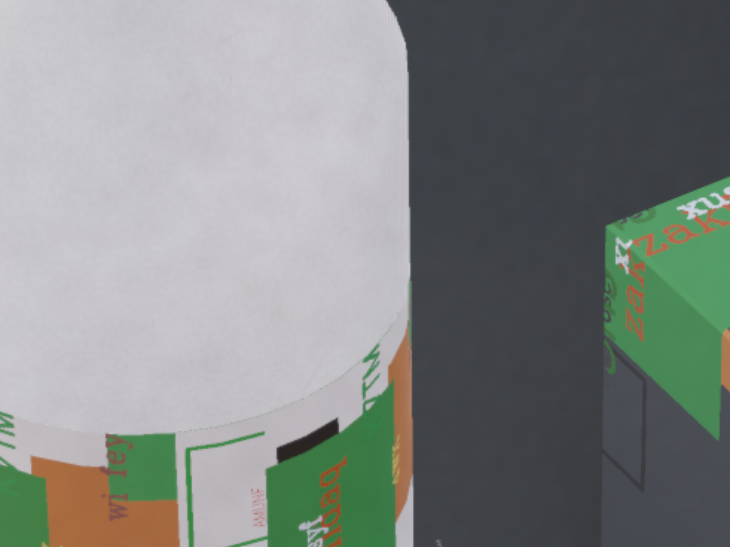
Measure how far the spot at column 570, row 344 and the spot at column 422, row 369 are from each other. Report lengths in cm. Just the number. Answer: 2.8
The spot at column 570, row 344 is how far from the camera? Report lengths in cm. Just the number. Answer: 110.5
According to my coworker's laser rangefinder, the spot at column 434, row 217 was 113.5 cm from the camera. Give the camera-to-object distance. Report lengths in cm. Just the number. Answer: 113.5
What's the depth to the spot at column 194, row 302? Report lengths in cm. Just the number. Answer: 83.7
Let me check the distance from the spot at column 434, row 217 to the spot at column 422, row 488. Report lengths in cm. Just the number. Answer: 7.8
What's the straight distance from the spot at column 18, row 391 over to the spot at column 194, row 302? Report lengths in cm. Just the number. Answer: 3.1
